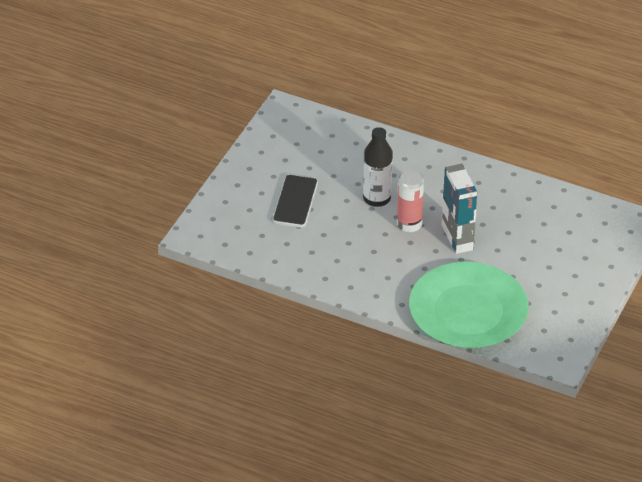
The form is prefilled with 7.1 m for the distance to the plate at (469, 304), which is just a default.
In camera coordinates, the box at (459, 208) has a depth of 5.23 m.
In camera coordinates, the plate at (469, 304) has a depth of 5.21 m.
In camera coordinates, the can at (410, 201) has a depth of 5.3 m.
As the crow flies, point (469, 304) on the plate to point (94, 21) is 1.97 m.
